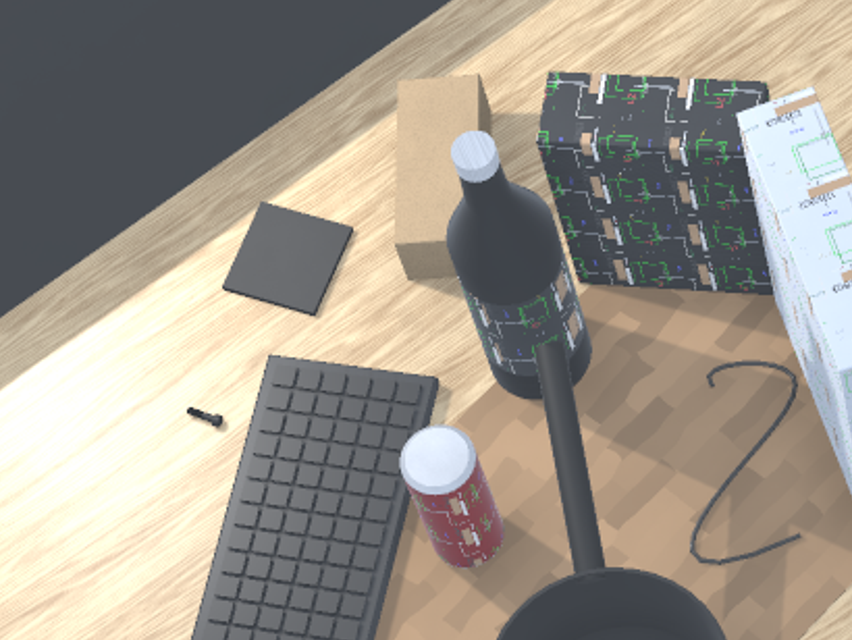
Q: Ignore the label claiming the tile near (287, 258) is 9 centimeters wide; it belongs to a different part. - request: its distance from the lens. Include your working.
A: Real size: about 7.4 cm
Opposite edges: (245, 239), (330, 277)
Apparent size = sqrt((330 - 245)^2 + (277 - 239)^2) = 93 px
Focal length: about 4010 px
Depth = focal length * real size / apparent size = 4010 * 7.4 / 93 = 319.1 cm
